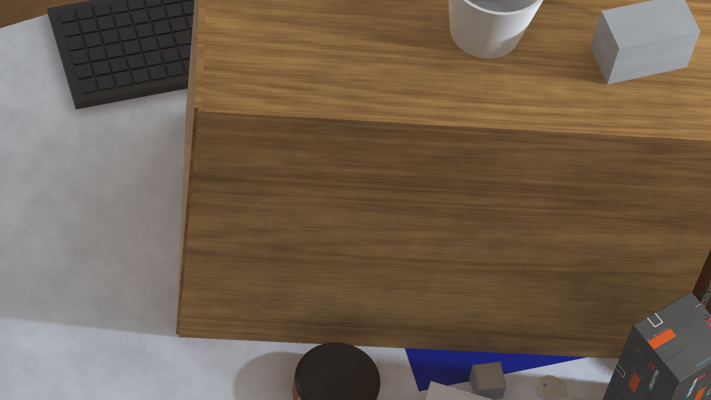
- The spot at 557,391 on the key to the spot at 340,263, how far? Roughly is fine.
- about 0.3 m
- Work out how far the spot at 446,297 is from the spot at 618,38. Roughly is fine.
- about 0.4 m
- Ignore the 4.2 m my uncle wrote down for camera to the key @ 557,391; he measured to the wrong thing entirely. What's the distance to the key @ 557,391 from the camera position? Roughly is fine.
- about 2.4 m
